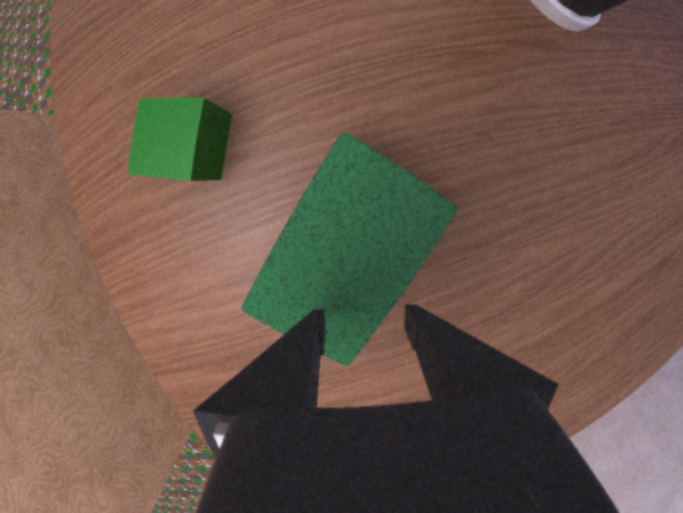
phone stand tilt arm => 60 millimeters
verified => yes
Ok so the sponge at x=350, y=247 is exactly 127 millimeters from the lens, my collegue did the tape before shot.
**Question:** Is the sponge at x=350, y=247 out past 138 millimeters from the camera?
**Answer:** Nope.

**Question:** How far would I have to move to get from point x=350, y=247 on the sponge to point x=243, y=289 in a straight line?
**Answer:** 76 millimeters.

